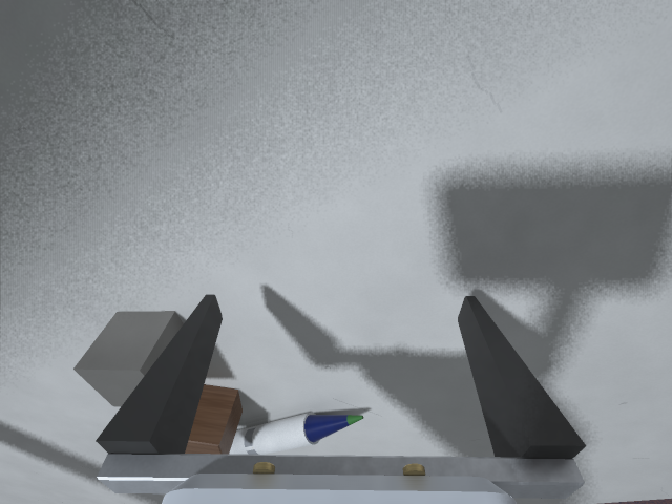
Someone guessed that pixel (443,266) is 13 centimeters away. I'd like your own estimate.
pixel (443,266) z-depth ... 13.7 centimeters
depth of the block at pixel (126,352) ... 15.8 centimeters
